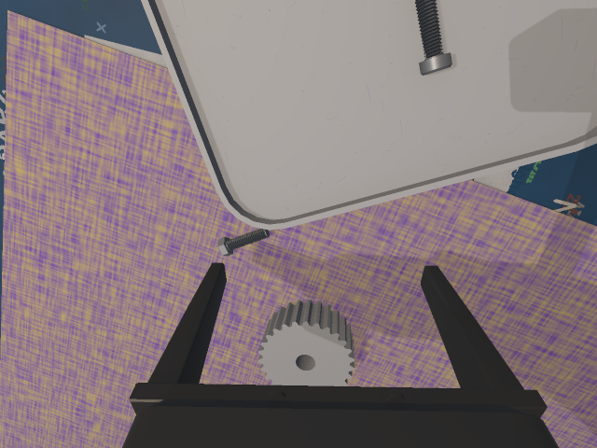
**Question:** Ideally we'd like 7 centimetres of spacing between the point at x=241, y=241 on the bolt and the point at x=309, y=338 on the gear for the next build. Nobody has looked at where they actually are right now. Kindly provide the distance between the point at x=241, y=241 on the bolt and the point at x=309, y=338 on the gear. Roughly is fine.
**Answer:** 6 centimetres

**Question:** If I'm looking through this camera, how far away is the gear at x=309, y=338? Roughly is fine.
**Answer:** 18 centimetres

